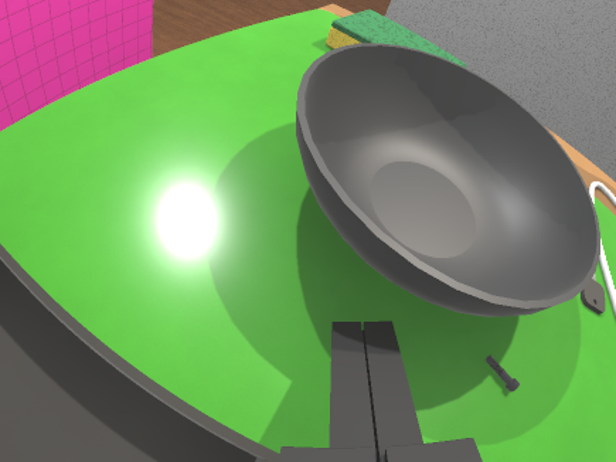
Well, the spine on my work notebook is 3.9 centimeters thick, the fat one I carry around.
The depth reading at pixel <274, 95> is 22.6 centimeters.
